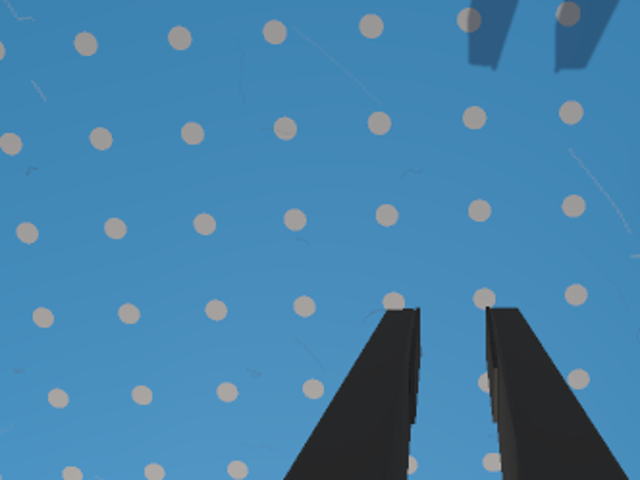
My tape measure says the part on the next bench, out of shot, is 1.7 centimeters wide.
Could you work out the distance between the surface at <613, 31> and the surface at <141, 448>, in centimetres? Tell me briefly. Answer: Around 15.7 centimeters, point to point.
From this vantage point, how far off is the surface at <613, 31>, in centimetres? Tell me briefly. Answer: Close to 15.8 centimeters.
